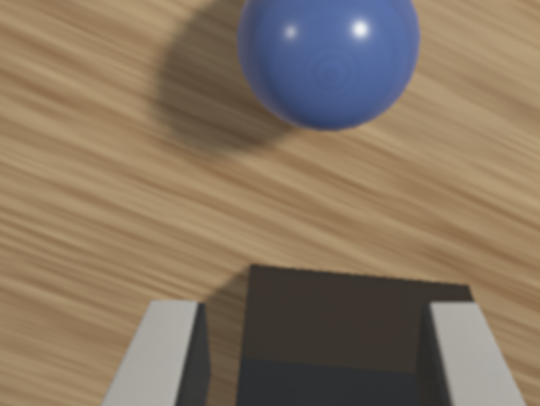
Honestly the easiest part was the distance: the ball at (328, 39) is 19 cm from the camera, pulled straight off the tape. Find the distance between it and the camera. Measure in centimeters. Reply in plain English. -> The camera is 19 cm from the ball at (328, 39).
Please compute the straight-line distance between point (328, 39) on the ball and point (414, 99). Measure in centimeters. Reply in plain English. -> I get 7.7 cm.
